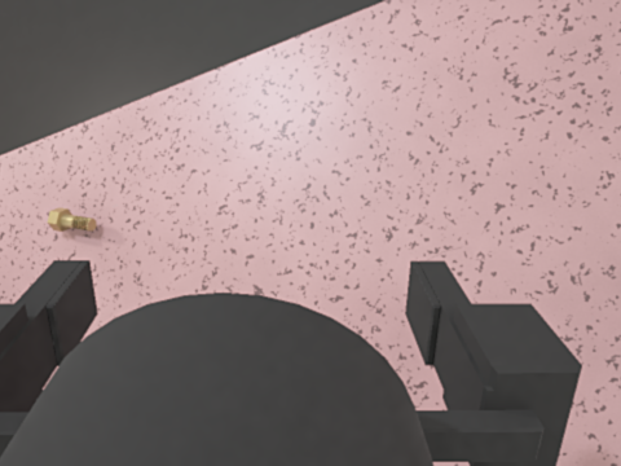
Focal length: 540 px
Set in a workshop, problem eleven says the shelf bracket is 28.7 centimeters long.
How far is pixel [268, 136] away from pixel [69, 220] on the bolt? 13 centimeters
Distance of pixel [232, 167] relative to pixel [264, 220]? 3.8 centimeters
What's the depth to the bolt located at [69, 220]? 31.6 centimeters
